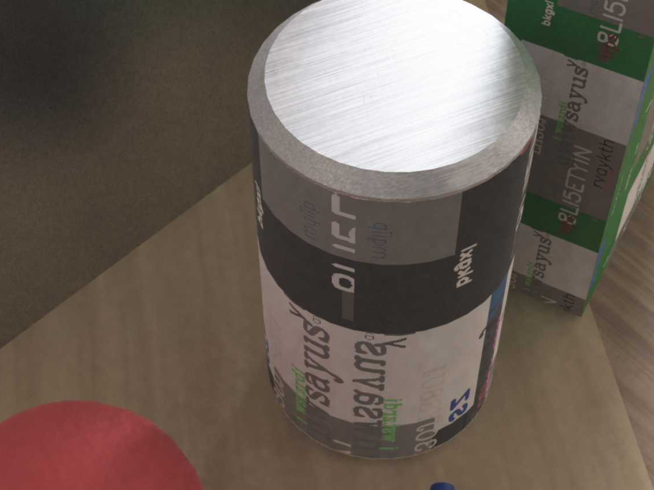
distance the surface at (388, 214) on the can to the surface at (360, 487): 4 inches.
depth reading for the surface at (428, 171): 11 inches.
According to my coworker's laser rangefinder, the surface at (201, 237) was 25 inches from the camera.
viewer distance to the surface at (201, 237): 25 inches.
